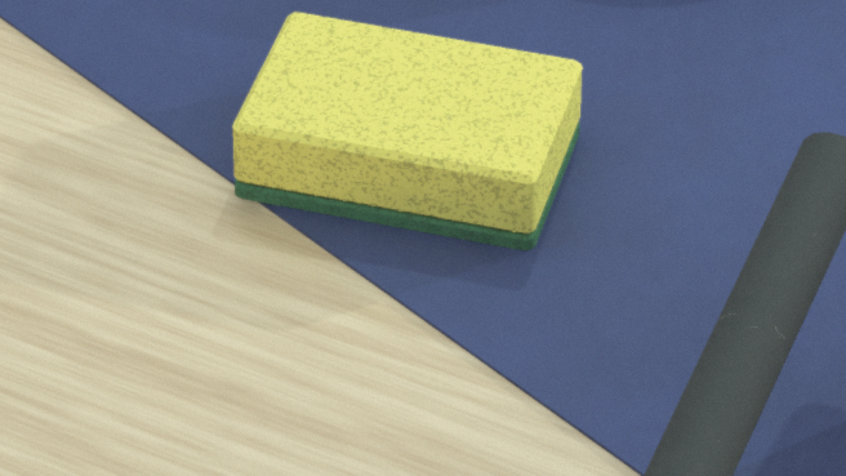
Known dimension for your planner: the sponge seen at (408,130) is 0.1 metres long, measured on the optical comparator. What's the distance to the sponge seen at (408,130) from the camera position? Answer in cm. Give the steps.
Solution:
Real size ≈ 10.0 cm, as given
Edge pixels: (246, 100), (569, 159)
Size in the image = √((569 - 246)² + (159 - 100)²) = 328 px
Focal length ≈ 4120 px
Distance = focal length × real size / size in the image = 4120 × 10.0 / 328 = 125.6 cm
